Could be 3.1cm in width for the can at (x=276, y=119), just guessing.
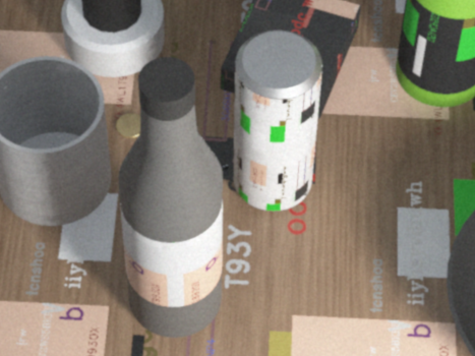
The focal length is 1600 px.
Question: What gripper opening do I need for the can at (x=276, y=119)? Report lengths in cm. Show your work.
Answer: Depth ≈ 100.4 cm
Edges: (234, 119), (316, 121)
Size in pixels = √((316 - 234)² + (121 - 119)²) = 82 px
Actual size = depth × size in pixels / focal length = 100.4 × 82 / 1600 = 5.1 cm
